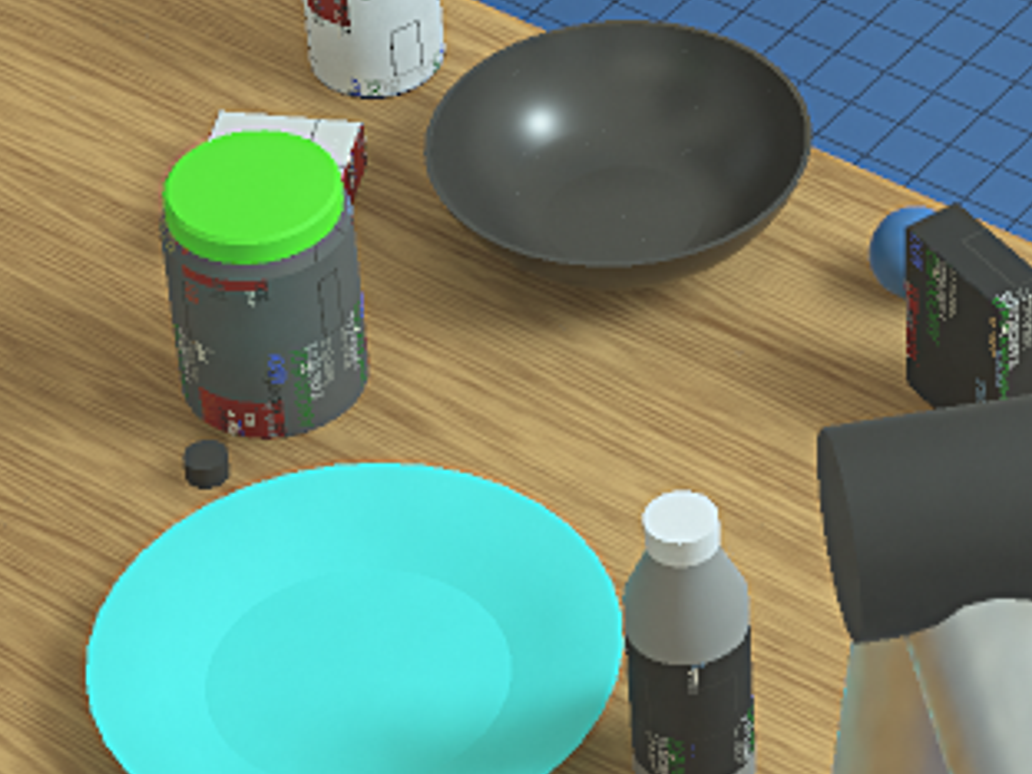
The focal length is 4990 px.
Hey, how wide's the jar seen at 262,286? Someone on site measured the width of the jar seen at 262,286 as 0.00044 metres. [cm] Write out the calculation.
0.00044 metres can't be right, so I'll go by the picture.
Distance: about 220.1 cm
Opposite edges: (169, 297), (359, 271)
Size in the image = sqrt((359 - 169)^2 + (297 - 271)^2) = 192 px
Actual size = distance * size in the image / focal length = 220.1 * 192 / 4990 = 8.5 cm
